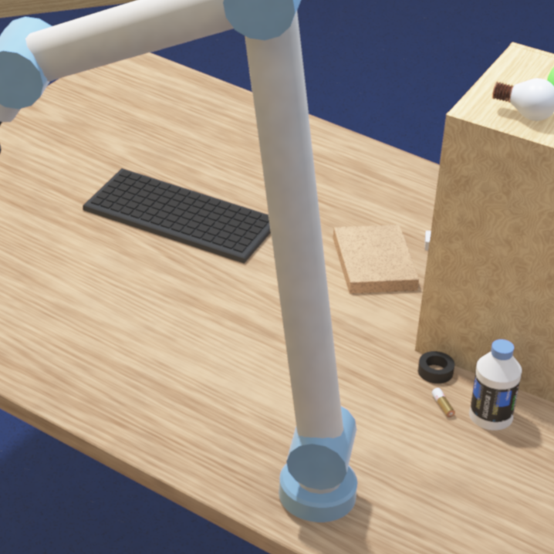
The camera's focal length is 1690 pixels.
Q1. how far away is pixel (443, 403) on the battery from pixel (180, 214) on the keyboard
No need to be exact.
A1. ~0.6 m

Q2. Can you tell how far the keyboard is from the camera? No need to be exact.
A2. ~2.8 m

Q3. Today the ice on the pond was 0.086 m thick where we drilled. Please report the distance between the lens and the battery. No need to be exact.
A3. ~2.4 m

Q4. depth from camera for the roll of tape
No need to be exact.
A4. ~2.5 m

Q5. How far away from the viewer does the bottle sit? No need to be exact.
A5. ~2.4 m

